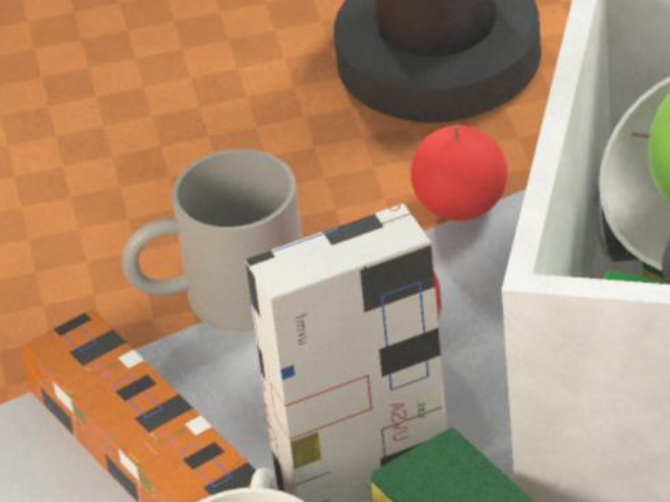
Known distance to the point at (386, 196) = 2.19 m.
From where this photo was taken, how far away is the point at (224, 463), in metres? around 1.95 m
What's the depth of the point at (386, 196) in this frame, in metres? 2.19 m
